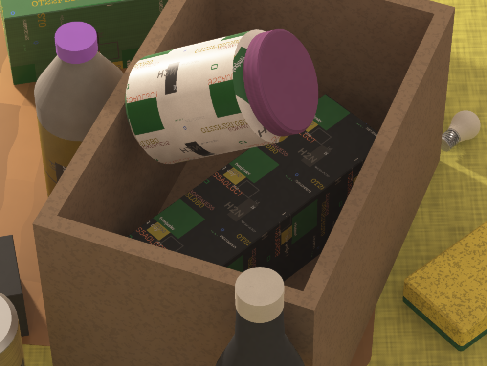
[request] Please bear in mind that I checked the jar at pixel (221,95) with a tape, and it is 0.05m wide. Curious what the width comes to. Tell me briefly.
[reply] 0.05m
